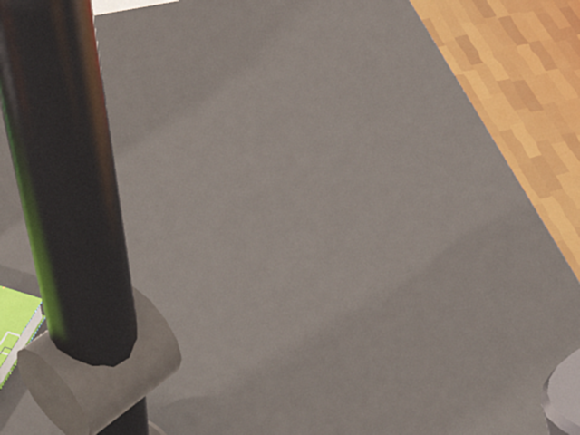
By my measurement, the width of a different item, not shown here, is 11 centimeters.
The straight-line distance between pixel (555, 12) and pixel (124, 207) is 157.4 centimeters.
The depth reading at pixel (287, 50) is 103.1 centimeters.
